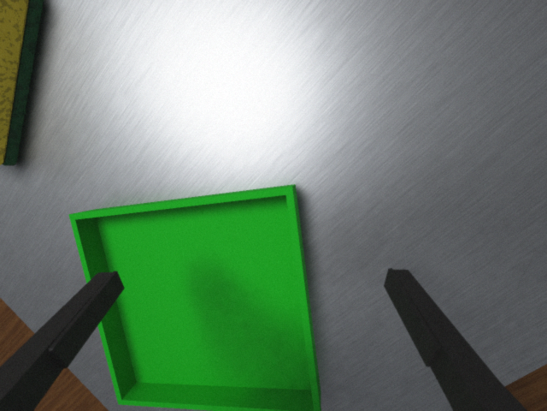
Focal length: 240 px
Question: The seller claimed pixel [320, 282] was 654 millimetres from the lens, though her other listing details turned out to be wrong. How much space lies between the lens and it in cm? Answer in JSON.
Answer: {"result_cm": 13.2}

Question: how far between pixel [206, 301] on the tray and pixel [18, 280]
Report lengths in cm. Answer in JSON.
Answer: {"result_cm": 14.6}

